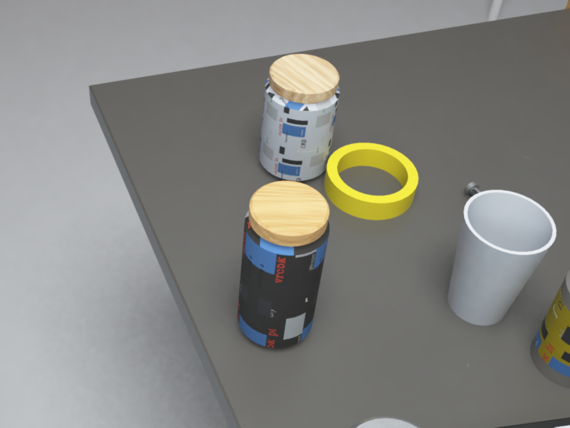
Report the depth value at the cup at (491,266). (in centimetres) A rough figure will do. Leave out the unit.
64
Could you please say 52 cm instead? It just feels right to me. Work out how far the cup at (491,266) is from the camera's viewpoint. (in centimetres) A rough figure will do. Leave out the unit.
64
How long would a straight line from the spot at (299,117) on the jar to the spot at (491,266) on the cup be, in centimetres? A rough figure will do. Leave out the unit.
24
